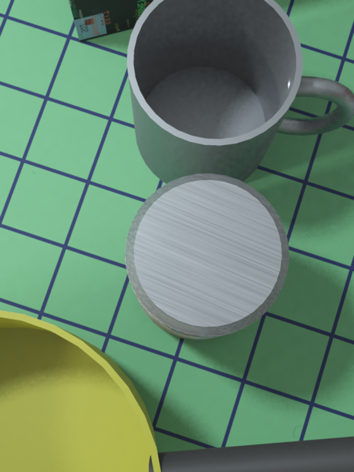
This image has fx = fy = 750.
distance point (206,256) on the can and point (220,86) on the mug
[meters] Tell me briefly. 0.159 metres
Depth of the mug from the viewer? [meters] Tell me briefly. Close to 0.457 metres.
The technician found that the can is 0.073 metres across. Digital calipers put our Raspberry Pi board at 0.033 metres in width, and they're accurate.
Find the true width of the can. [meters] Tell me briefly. 0.073 metres
